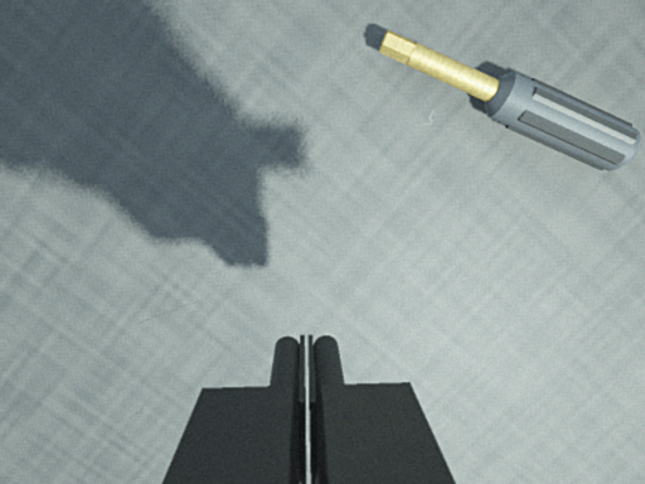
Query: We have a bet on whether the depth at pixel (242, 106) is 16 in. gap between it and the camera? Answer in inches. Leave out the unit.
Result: 5.8
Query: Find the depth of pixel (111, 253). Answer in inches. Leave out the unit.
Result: 6.2
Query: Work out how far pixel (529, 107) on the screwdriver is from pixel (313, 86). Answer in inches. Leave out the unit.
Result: 2.8
